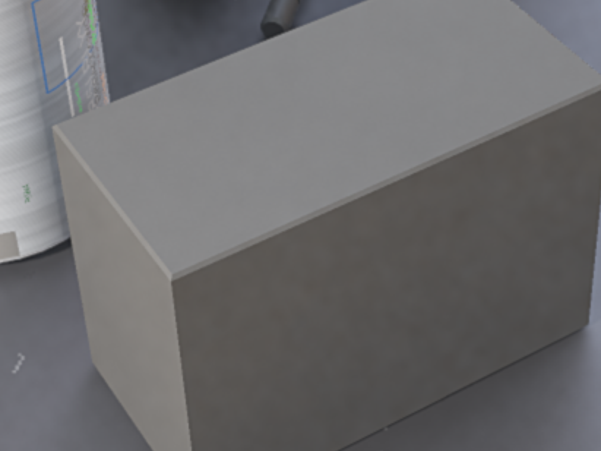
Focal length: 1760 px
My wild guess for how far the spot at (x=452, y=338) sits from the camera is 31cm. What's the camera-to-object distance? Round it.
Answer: 40cm
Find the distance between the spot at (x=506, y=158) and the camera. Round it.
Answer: 37cm
